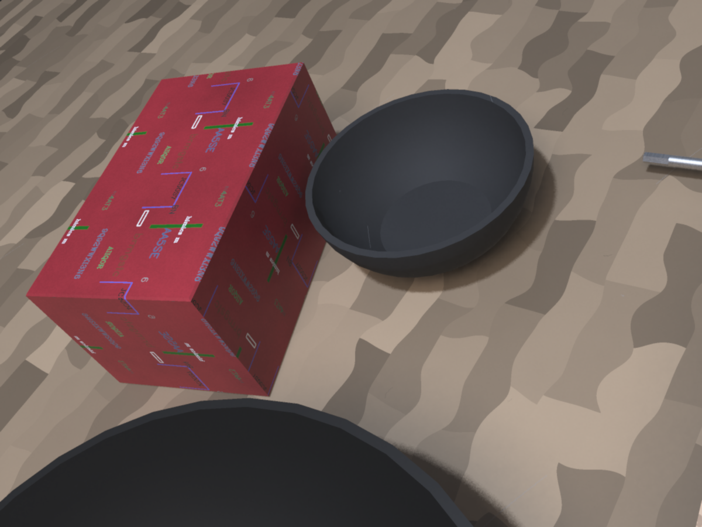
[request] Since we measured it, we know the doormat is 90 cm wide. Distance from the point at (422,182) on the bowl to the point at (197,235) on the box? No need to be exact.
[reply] 12 cm
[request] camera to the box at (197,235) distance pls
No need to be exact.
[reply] 27 cm
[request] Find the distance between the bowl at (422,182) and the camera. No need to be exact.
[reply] 34 cm
